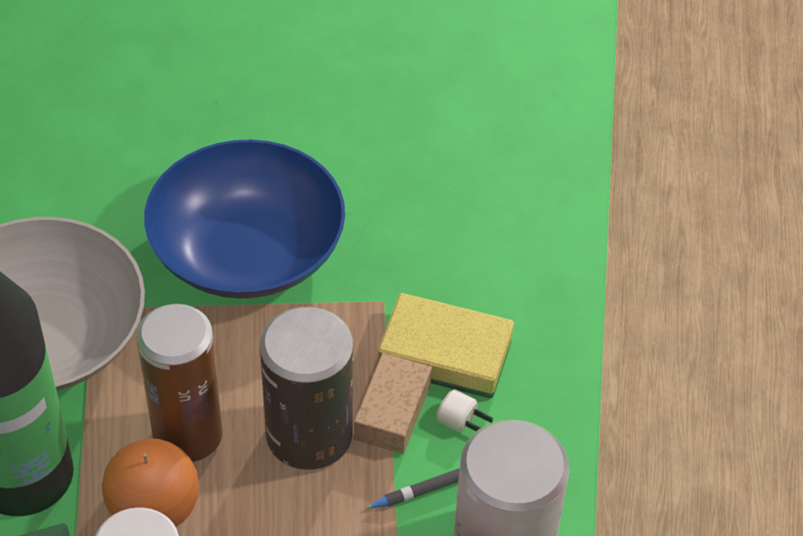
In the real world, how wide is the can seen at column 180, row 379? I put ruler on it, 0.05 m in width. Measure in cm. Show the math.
True size = 5.0 cm (your figure)
So the width is 5.0 cm.
